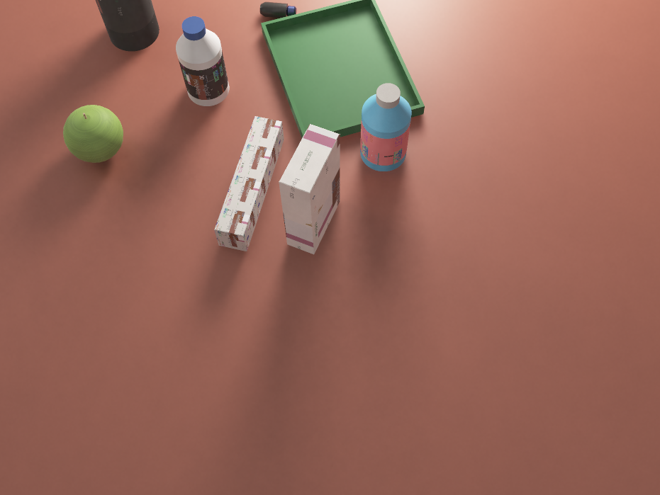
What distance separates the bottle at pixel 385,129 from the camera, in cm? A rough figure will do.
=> About 101 cm
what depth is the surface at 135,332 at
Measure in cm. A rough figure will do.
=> About 99 cm
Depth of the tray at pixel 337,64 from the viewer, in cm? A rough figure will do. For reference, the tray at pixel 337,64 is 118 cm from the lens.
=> 118 cm
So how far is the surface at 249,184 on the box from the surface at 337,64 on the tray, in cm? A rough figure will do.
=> About 26 cm
